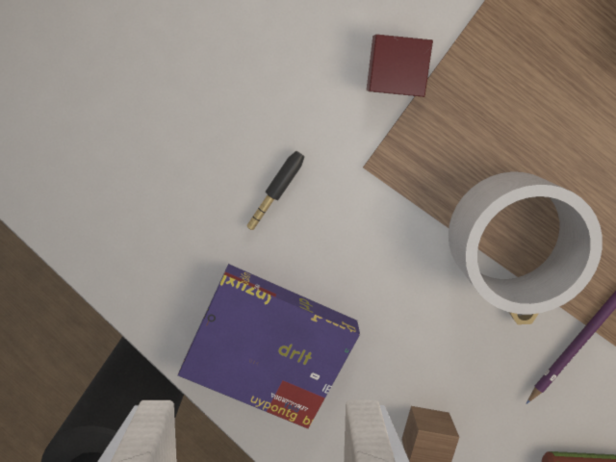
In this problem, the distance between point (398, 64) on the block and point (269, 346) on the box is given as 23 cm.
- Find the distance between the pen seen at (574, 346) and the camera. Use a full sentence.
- In camera coordinates, the pen seen at (574, 346) has a depth of 46 cm.
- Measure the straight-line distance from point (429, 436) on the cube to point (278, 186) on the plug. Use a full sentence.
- Going straight from point (429, 436) on the cube to point (278, 186) on the plug covers 23 cm.
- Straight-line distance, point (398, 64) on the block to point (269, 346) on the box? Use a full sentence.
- A straight line from point (398, 64) on the block to point (269, 346) on the box would be 23 cm long.
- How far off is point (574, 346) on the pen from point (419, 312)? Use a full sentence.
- Taking depth into account, point (574, 346) on the pen and point (419, 312) are 13 cm apart.
